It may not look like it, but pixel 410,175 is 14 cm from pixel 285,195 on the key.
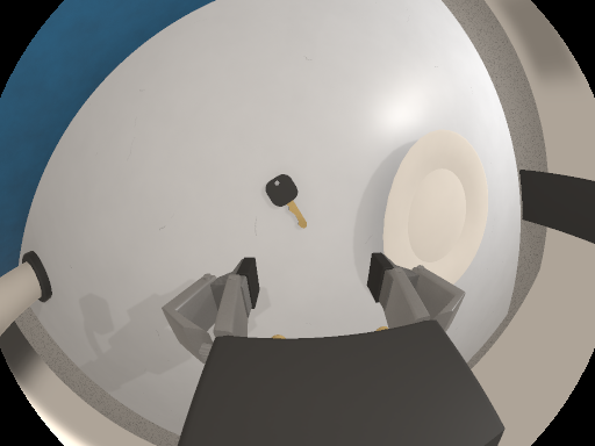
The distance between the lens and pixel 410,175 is 19.5 cm.
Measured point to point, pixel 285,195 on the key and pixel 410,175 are 14 cm apart.
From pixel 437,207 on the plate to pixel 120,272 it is 41.6 cm.
